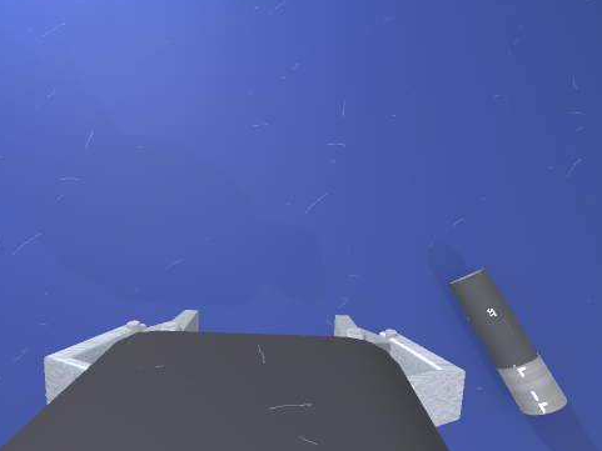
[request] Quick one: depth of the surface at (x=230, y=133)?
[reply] 22.3 centimetres.
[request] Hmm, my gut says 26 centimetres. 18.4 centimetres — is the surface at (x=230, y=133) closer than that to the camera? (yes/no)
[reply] No.
